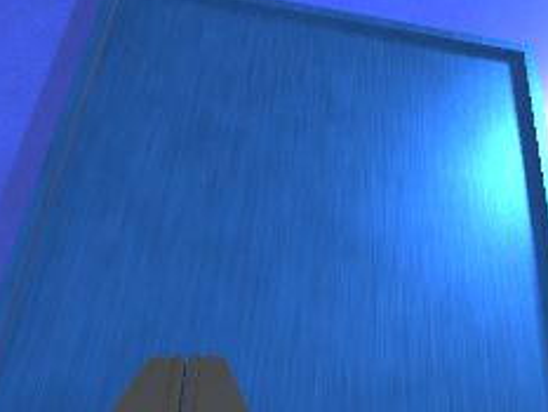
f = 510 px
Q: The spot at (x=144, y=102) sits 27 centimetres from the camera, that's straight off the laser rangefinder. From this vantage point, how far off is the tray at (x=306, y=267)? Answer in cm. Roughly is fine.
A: around 24 centimetres
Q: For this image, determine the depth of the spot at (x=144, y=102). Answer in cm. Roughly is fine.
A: 27 centimetres
